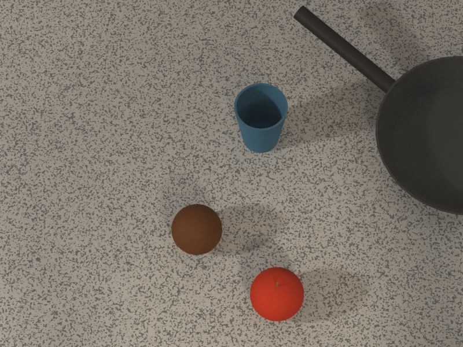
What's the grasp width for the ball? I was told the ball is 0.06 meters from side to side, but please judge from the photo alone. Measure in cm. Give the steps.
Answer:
Distance from the camera ≈ 164.7 cm
Opposite edges: (171, 229), (221, 229)
Apparent size = 221 − 171 = 50 px
Focal length ≈ 1270 px
Physical size = distance from the camera × apparent size ÷ focal length = 164.7 × 50 ÷ 1270 = 6.5 cm
